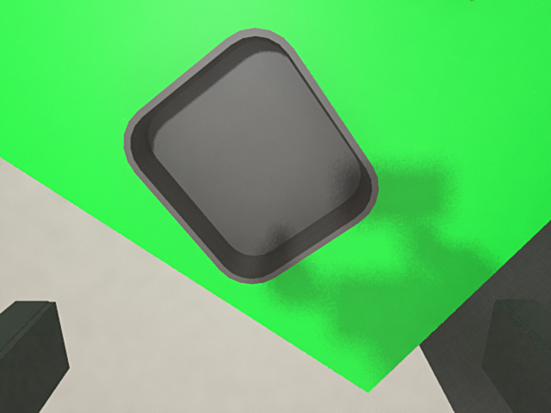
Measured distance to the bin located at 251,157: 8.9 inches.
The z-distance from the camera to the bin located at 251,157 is 8.9 inches.
